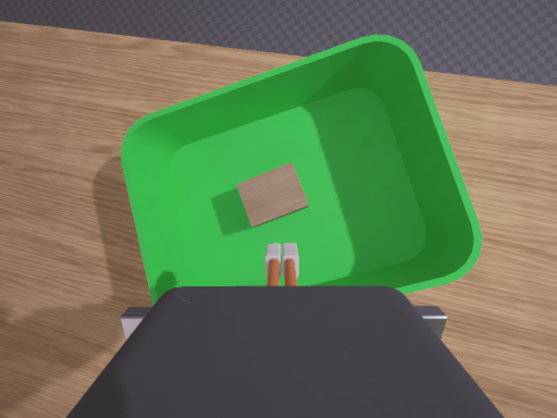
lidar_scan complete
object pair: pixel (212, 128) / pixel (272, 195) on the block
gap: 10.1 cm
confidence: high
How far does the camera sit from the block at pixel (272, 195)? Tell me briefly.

The camera is 20.6 cm from the block at pixel (272, 195).

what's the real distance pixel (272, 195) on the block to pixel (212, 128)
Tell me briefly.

Straight line: 10.1 cm.

